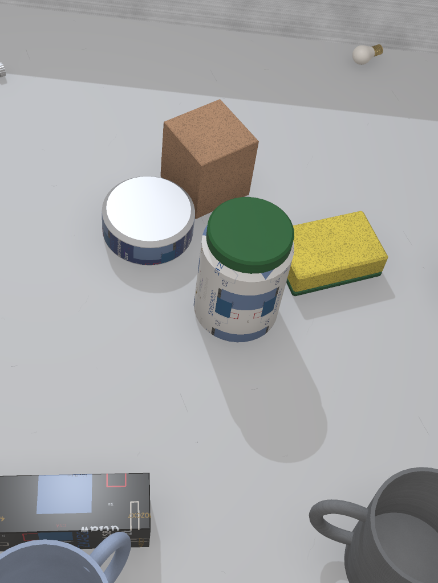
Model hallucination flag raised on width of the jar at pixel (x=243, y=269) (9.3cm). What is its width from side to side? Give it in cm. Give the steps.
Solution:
Depth ≈ 71.1 cm
Endpoints: (200, 258), (286, 280)
Apparent size = sqrt((286 - 200)^2 + (280 - 258)^2) = 89 px
Focal length ≈ 880 px
Real size = depth * apparent size / focal length = 71.1 * 89 / 880 = 7.2 cm
